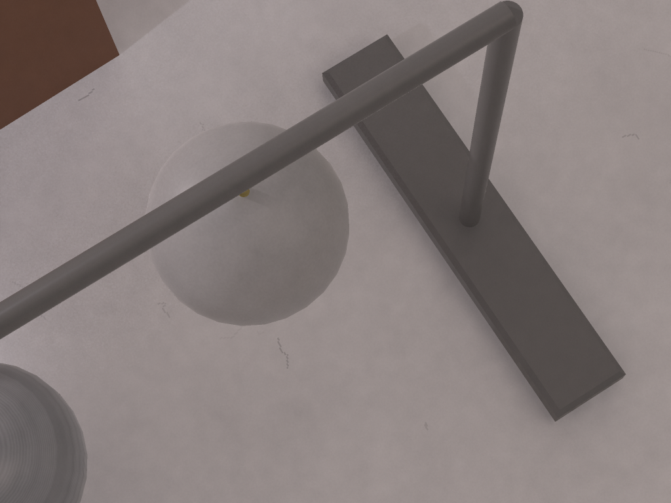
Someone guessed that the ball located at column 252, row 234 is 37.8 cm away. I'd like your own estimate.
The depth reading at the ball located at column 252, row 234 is 38.1 cm.
